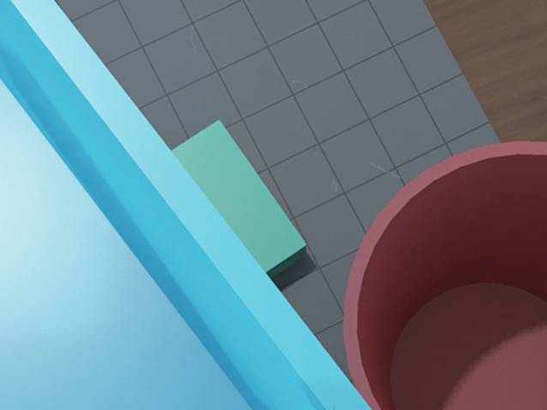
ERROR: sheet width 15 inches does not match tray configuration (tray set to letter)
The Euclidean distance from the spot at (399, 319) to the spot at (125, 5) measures 5 inches.
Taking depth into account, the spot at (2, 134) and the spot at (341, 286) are 4 inches apart.
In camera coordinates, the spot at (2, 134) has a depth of 21 inches.
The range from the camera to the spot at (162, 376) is 20 inches.
